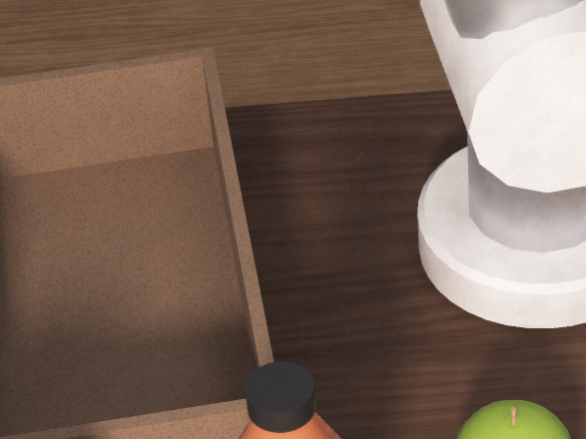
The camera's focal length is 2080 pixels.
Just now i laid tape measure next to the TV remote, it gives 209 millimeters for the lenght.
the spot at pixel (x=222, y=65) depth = 2725 millimeters
